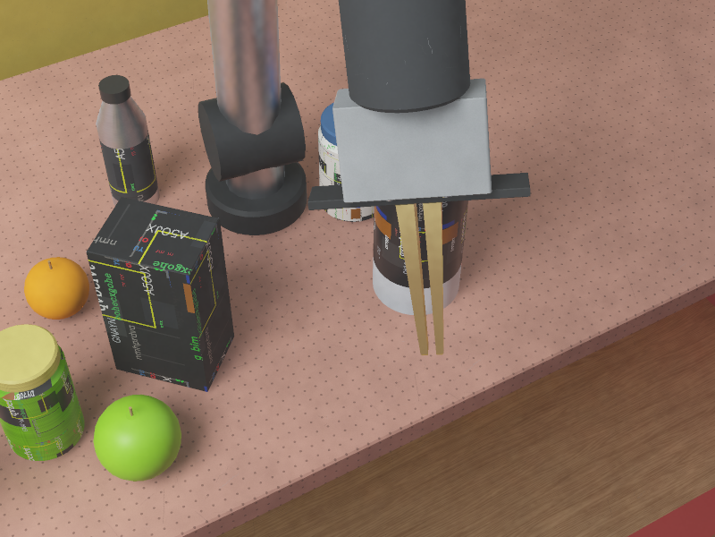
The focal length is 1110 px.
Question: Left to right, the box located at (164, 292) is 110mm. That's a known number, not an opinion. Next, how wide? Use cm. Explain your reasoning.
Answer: Actual span ≈ 11.0 cm (as stated)
Answer: 11.0 cm
